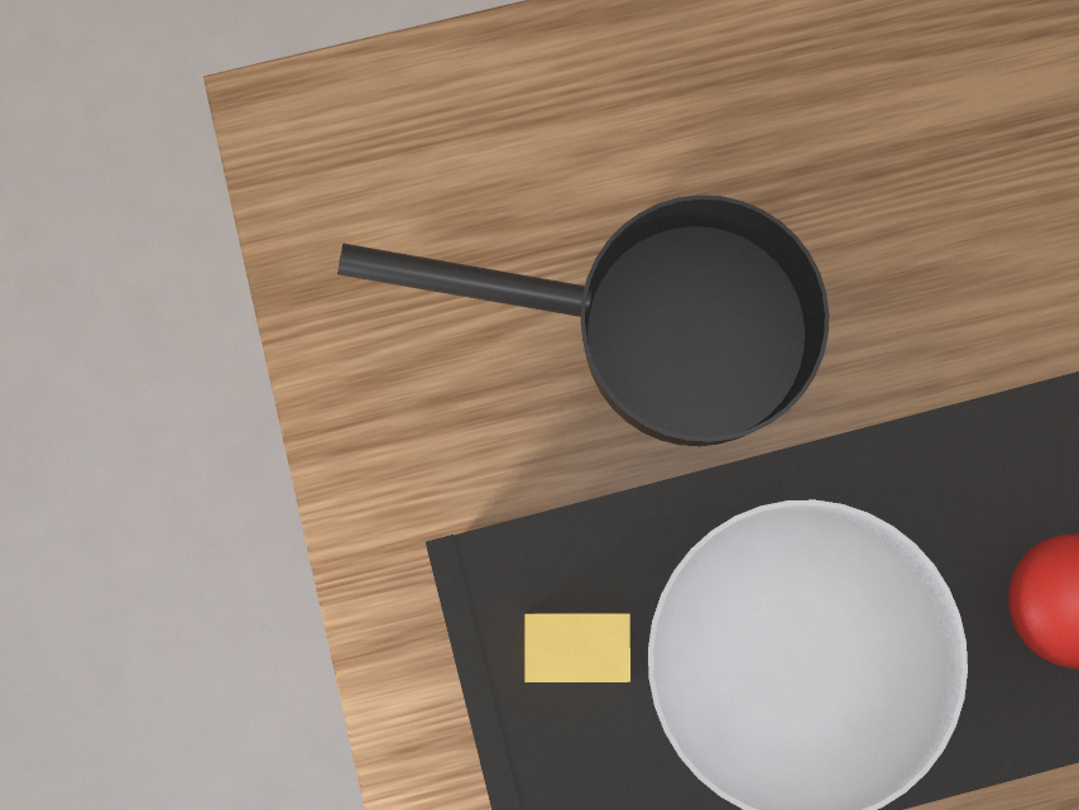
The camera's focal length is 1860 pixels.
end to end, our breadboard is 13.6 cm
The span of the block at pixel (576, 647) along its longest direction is 6 cm.
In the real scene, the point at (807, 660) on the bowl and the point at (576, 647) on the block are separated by 13.6 cm, point to point.
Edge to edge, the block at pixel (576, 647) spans 3.9 cm.
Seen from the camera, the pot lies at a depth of 136 cm.
